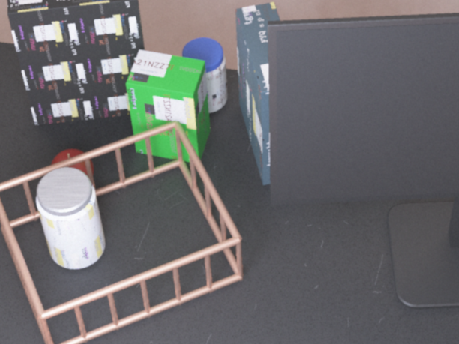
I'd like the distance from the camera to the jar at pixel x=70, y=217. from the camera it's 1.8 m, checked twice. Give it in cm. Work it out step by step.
Depth ≈ 180.0 cm (your figure)
No estimate is needed, so the answer is 180.0 cm.
